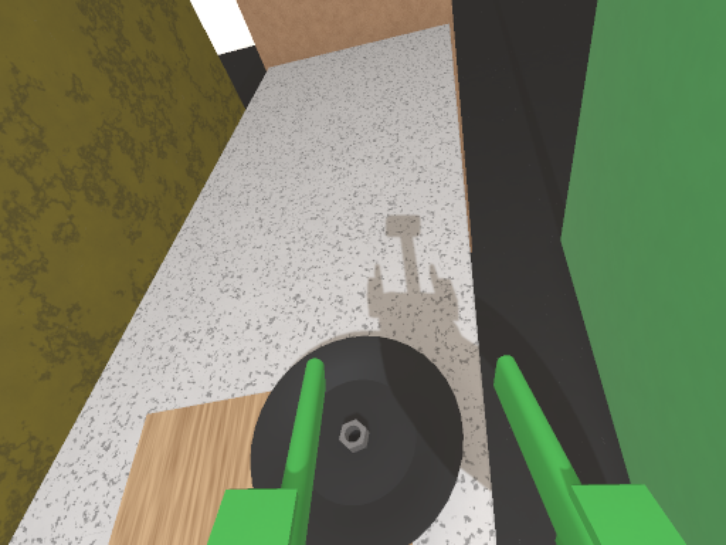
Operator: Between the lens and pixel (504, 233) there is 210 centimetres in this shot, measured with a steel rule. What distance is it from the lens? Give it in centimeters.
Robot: 210 centimetres
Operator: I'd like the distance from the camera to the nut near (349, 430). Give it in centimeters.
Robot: 50.7 centimetres
